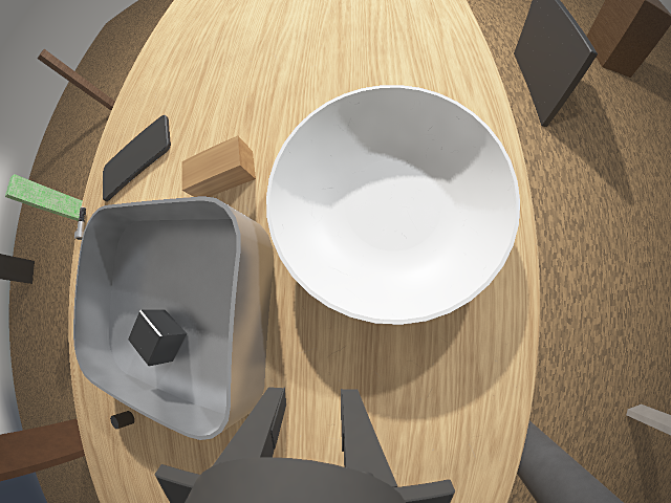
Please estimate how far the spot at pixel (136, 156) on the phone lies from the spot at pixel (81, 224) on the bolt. approximately 14.5 centimetres
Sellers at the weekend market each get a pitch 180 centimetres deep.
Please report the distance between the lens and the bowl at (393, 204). approximately 22.7 centimetres
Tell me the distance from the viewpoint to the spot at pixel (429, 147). approximately 22.4 centimetres
